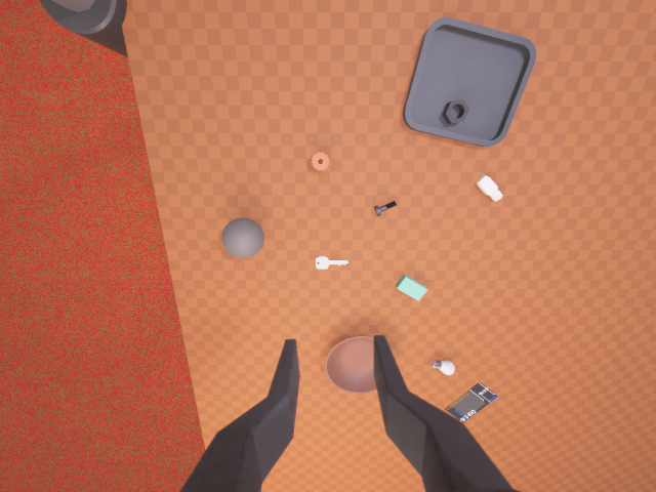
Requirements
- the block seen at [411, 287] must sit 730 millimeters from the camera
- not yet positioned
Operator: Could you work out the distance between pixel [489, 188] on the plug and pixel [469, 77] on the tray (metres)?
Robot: ~0.143m.
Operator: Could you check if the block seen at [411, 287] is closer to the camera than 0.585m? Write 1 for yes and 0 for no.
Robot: 1
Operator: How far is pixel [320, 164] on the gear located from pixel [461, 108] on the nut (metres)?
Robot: ~0.192m.
